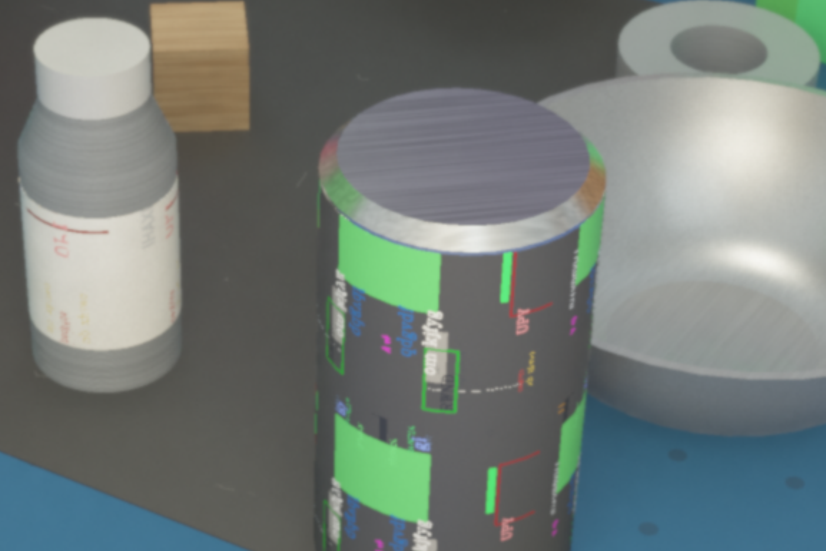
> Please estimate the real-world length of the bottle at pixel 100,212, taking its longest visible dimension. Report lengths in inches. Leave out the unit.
4.1
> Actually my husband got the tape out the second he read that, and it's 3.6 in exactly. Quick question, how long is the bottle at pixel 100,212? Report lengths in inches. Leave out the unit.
3.6
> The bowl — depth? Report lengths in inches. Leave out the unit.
25
